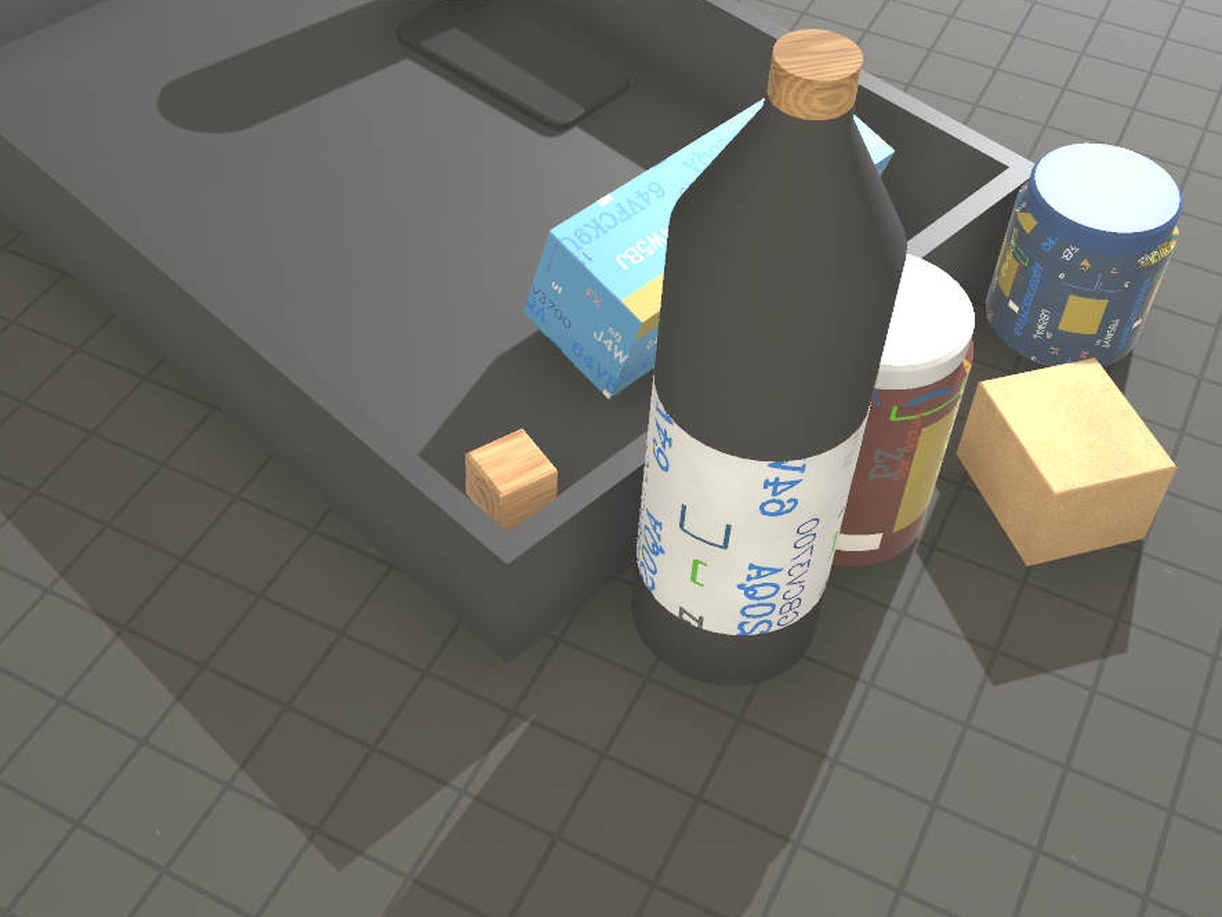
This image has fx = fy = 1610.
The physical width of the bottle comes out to 8.4 cm.
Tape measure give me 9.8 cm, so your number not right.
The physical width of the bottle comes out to 9.8 cm.
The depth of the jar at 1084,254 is 95.9 cm.
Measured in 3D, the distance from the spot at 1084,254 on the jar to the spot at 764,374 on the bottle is 36.4 cm.
